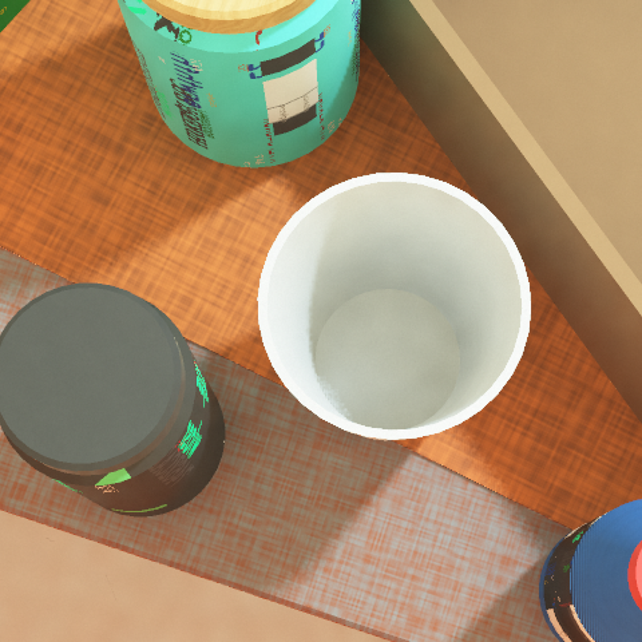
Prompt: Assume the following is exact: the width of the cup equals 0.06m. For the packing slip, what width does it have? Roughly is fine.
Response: 0.06m.

